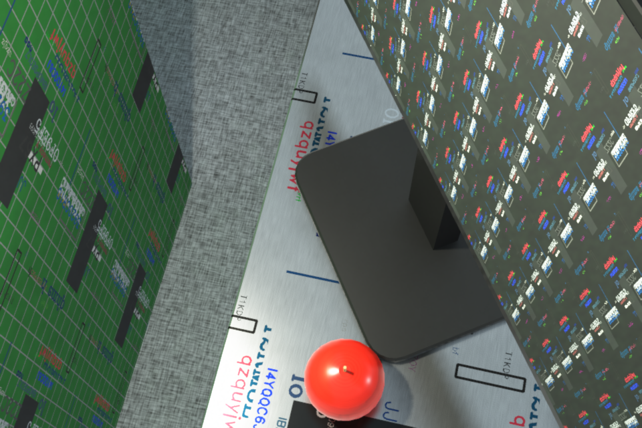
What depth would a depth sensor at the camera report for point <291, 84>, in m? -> approximately 1.831 metres
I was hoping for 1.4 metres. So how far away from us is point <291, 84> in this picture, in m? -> approximately 1.831 metres
